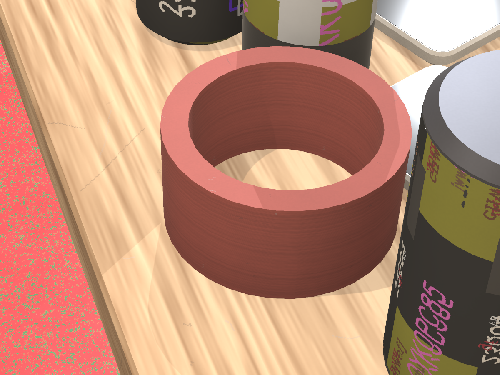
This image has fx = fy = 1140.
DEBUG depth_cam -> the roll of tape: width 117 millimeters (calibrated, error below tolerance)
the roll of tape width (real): 117 millimeters.
